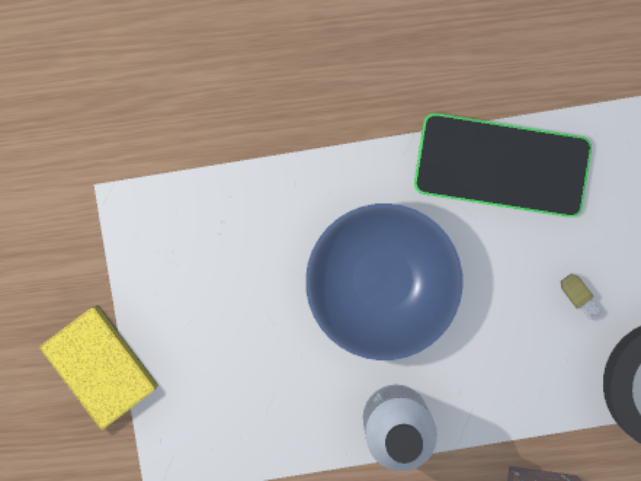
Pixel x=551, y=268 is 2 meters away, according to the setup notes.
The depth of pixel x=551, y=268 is 2 meters.
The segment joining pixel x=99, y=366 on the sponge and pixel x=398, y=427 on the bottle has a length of 0.35 meters.
